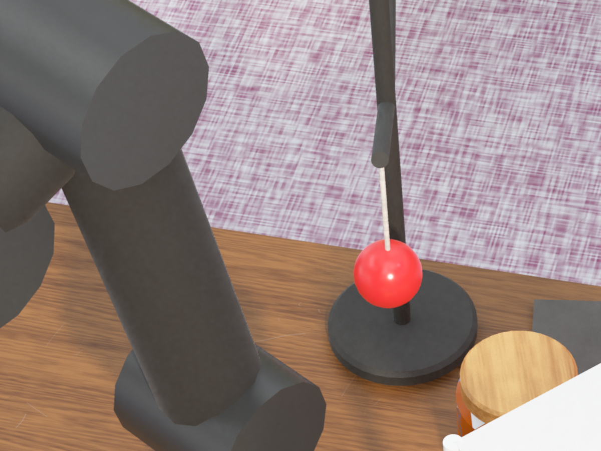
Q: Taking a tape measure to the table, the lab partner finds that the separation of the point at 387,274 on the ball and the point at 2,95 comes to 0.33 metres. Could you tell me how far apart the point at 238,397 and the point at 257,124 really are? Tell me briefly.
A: I get 1.29 metres.
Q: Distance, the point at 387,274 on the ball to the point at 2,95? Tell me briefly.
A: It comes to 0.33 metres.
